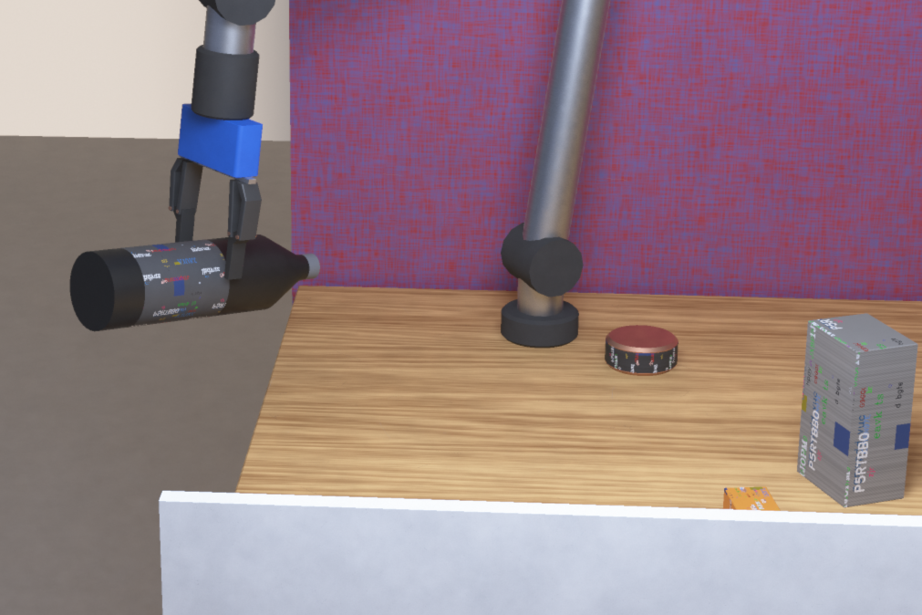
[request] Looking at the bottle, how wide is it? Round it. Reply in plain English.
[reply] The physical width of the bottle comes out to 9 cm.
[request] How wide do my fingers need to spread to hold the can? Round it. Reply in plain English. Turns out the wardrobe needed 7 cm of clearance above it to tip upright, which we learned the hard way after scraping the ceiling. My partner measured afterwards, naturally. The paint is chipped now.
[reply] The width of the can is 8 cm.
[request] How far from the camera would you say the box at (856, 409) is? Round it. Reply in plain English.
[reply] The camera is separated from the box at (856, 409) by 212 cm.
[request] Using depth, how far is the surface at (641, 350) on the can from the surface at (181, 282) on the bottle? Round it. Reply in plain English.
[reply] A string stretched from the surface at (641, 350) on the can to the surface at (181, 282) on the bottle would measure 55 cm.
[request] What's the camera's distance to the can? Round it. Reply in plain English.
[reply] The distance from the camera to the can is 248 cm.
